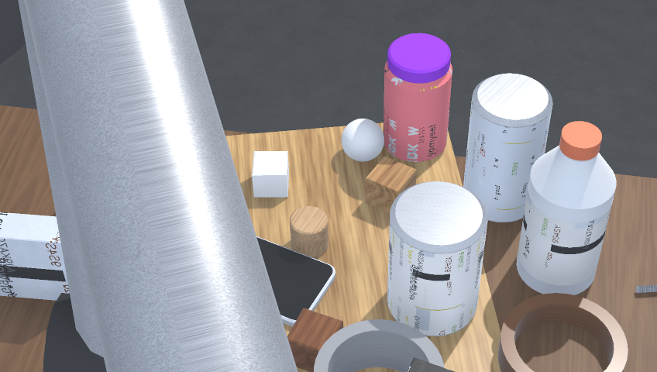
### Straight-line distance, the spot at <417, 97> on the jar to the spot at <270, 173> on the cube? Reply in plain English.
The distance is about 14.6 centimeters.

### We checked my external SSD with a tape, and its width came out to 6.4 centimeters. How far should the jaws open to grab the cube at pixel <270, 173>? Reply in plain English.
Probably around 3.2 centimeters.

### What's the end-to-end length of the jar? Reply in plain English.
Around 11.9 centimeters, longest side.

